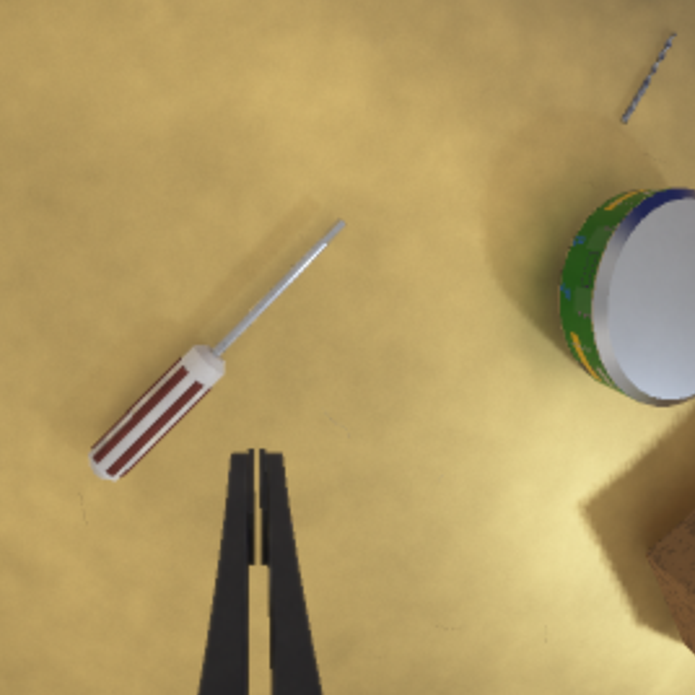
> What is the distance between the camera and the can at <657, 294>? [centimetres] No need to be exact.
22cm
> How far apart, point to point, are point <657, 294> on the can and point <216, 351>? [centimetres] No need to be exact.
16cm
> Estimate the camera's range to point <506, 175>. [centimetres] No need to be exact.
24cm
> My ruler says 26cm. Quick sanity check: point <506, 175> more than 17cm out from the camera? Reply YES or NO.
YES
